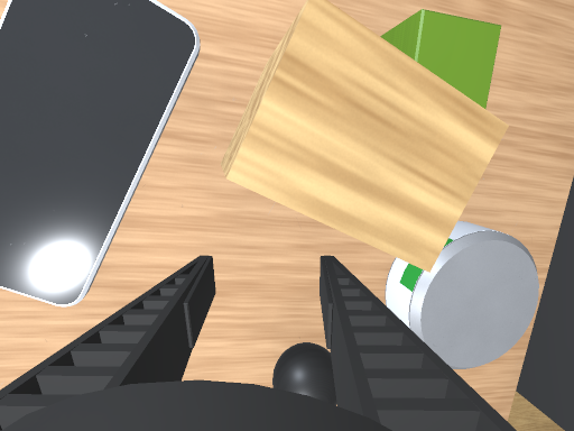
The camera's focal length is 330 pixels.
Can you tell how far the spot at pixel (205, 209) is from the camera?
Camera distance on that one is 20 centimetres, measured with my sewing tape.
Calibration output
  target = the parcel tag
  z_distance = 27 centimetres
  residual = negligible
20 centimetres
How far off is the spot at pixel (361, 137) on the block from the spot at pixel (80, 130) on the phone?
14.4 centimetres
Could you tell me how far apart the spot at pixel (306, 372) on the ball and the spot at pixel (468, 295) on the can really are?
11.1 centimetres
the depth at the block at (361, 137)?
11.4 centimetres
